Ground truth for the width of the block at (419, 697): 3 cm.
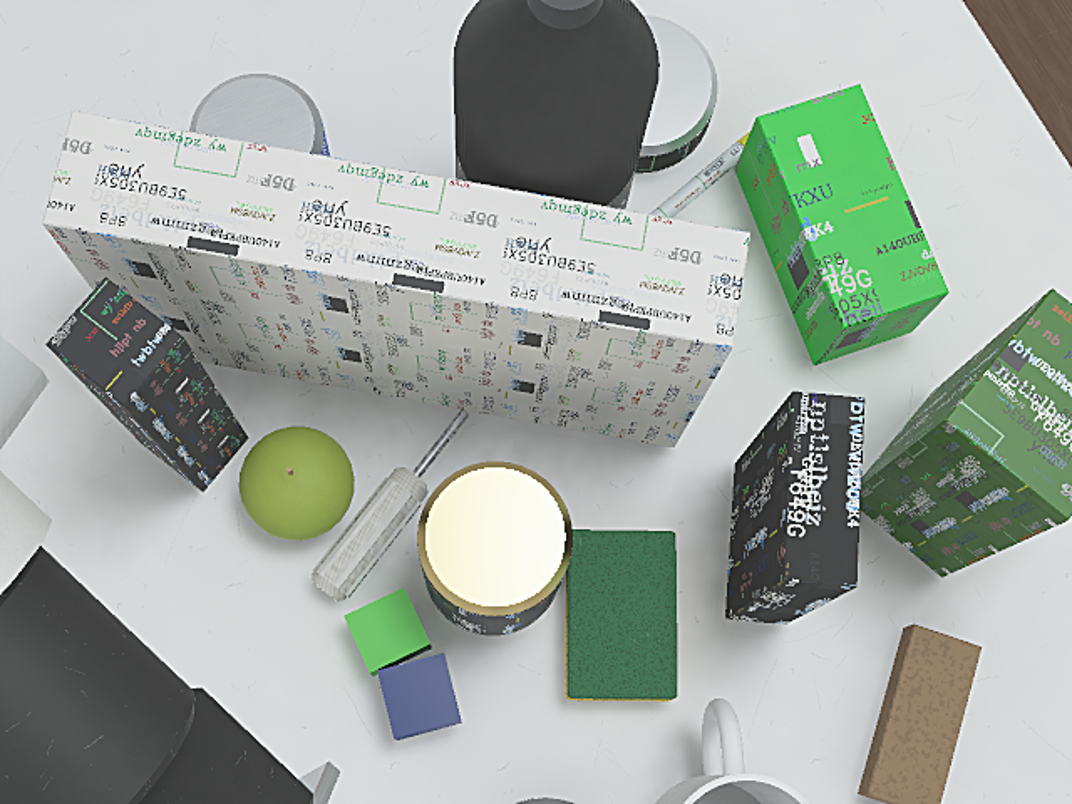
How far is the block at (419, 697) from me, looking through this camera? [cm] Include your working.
Physical span = 3.0 cm (as stated)
Endpoints: (385, 705), (452, 688)
Span in pixels = sqrt((452 - 385)^2 + (705 - 688)^2) = 69 px
Focal length: about 1620 px
Depth = focal length * physical span / span in pixels = 1620 * 3.0 / 69 = 70.4 cm
